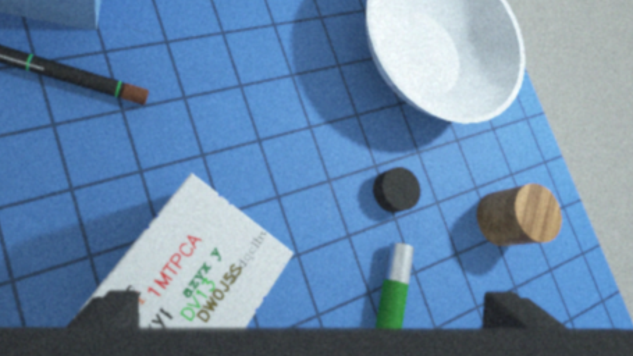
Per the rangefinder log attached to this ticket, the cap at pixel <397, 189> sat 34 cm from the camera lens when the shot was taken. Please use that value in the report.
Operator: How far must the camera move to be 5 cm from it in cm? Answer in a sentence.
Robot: Going by the figure you gave, it's 29 cm.
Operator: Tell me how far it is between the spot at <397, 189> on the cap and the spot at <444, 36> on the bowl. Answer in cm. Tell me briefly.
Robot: 14.7 cm
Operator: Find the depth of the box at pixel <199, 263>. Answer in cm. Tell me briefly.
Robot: 22.9 cm.
